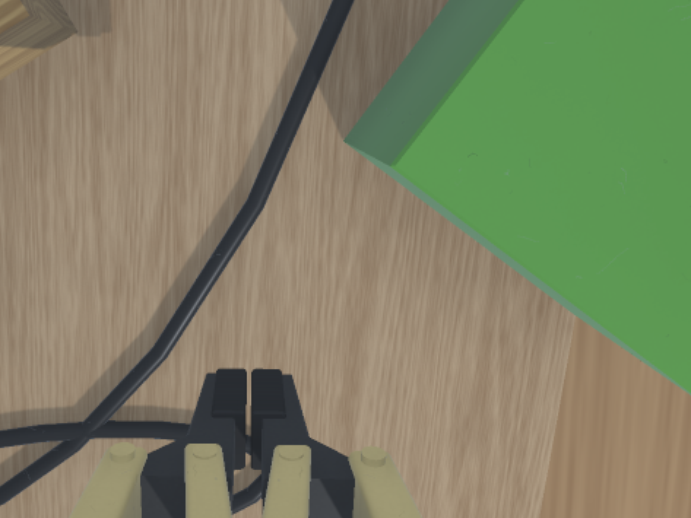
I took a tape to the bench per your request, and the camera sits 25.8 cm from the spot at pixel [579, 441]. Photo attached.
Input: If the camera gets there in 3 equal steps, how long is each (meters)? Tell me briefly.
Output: Going by the figure you gave, it's 0.086 meters.
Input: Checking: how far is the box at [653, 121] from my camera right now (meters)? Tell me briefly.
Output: Depth: 0.149 meters.
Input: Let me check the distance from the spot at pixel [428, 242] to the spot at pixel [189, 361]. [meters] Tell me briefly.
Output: I get 0.094 meters.
